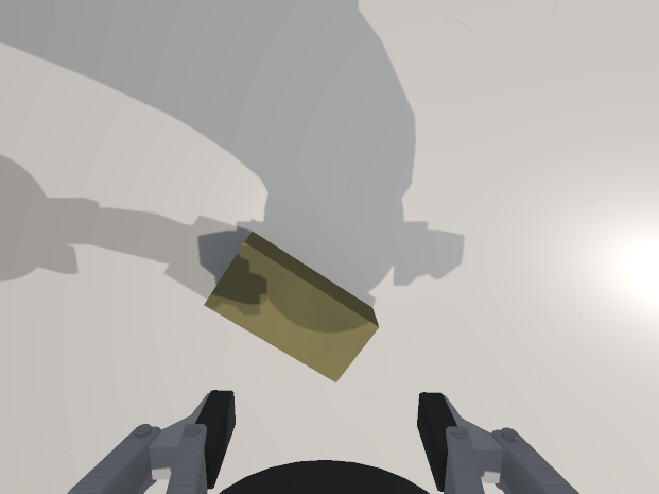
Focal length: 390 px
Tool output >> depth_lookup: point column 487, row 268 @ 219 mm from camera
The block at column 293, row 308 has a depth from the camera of 196 mm.
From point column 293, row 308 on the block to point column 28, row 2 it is 188 mm.
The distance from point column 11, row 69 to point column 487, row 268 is 262 mm.
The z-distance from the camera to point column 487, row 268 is 219 mm.
